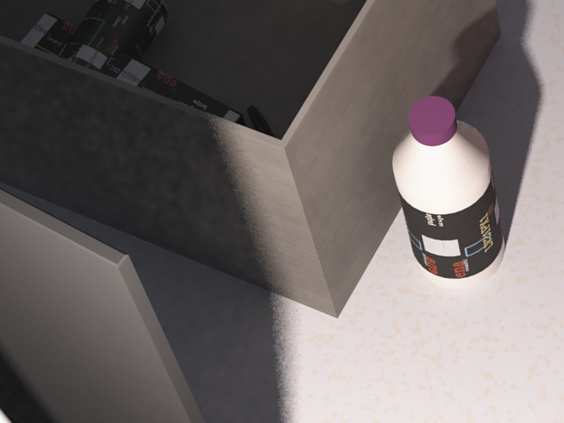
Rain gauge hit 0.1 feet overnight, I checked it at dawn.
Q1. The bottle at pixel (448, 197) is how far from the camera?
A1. The depth is 4.7 feet.

